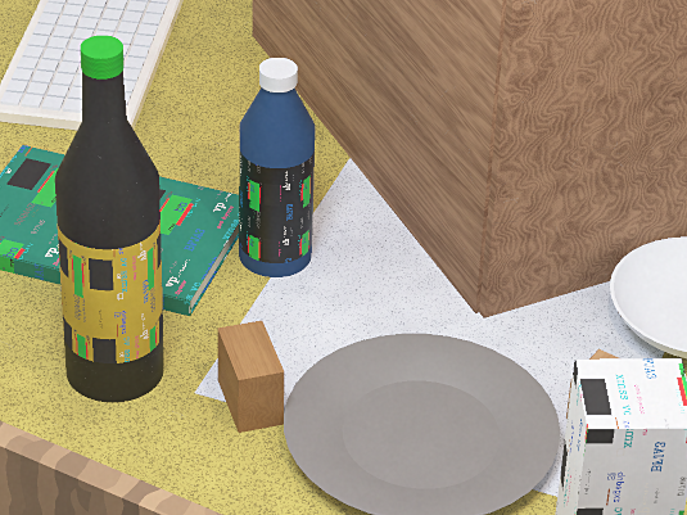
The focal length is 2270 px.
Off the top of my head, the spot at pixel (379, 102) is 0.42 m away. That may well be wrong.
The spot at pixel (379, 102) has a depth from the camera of 1.92 m.
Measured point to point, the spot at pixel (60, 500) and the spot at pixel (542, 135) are 0.49 m apart.
